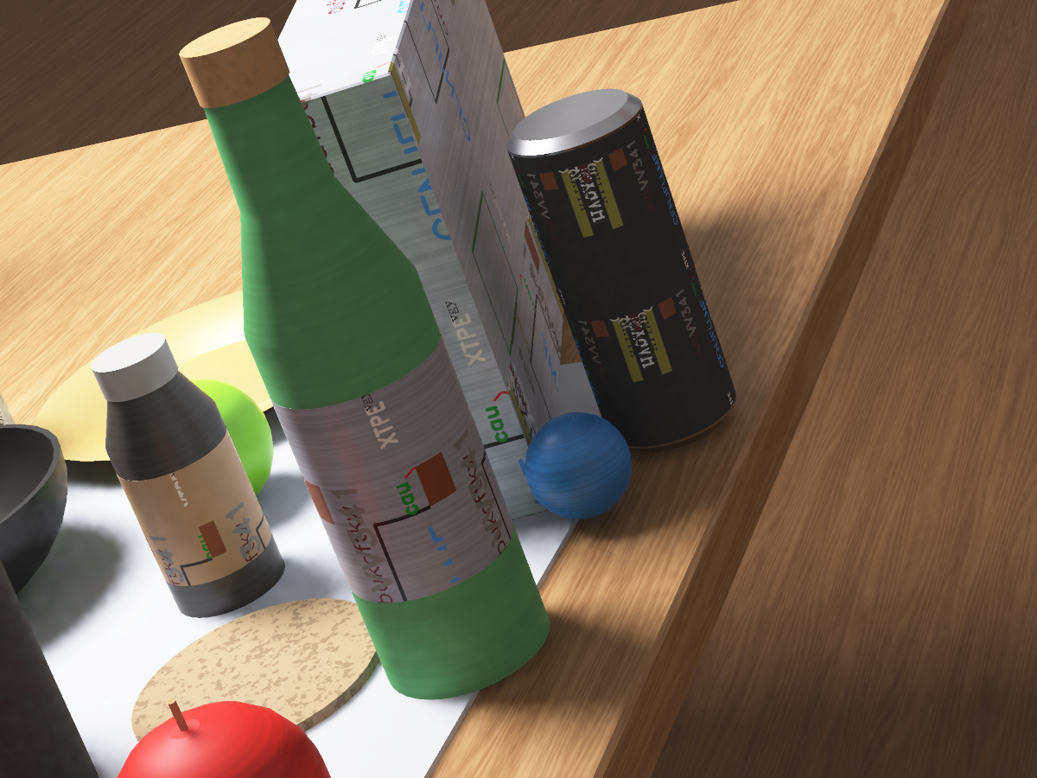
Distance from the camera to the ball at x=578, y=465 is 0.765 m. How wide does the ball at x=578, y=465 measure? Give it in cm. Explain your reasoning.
Distance = 76.5 cm (from the question)
Edges: (531, 442), (625, 489)
Apparent size = √((625 - 531)² + (489 - 442)²) = 105 px
Focal length ≈ 2260 px
Actual size = distance × apparent size / focal length = 76.5 × 105 / 2260 = 3.6 cm
